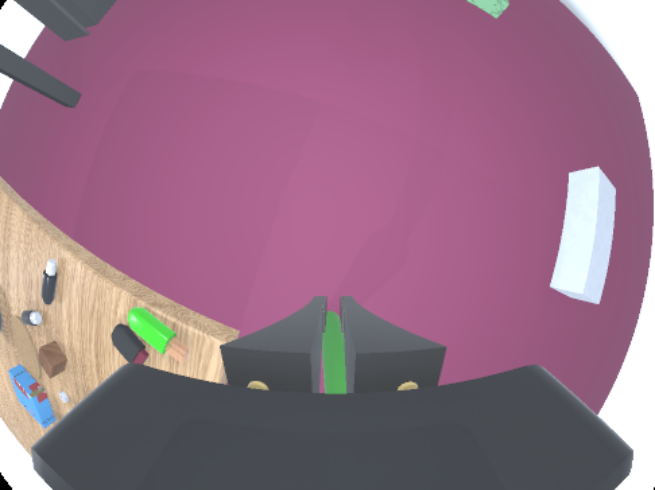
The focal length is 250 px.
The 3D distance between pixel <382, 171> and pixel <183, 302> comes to 1125 mm.
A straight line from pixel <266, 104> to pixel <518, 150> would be 1432 mm long.
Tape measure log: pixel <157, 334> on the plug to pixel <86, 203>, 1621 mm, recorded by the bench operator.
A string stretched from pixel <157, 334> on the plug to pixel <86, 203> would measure 1621 mm.
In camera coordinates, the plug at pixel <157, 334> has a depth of 139 mm.
